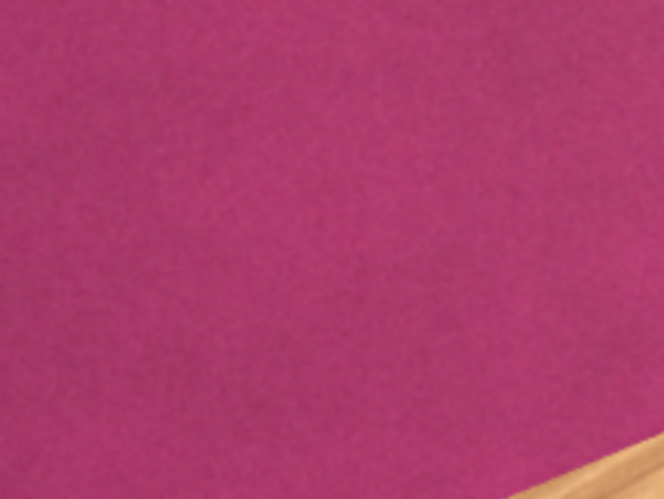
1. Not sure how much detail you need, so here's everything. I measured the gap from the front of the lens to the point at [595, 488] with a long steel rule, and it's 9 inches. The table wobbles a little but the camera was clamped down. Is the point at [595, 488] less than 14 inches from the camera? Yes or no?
yes
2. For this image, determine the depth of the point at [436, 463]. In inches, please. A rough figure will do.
9
